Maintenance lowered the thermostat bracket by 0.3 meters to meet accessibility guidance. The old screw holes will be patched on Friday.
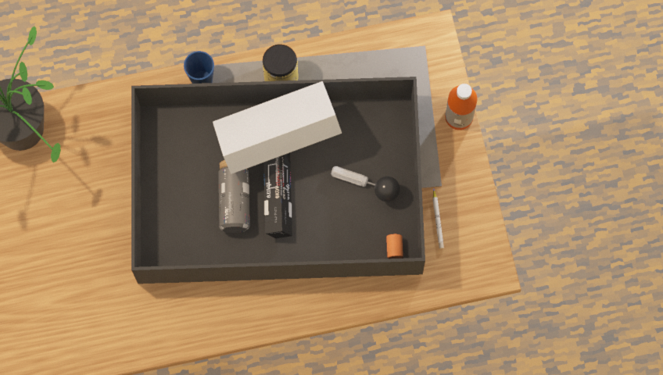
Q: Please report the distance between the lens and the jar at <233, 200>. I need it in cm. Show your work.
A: Physical size ≈ 12.4 cm
Edges: (233, 173), (234, 232)
Size in pixels = √((234 - 233)² + (232 - 173)²) = 59 px
Focal length ≈ 1780 px
Depth = focal length · physical size / size in pixels = 1780 · 12.4 / 59 = 374.1 cm
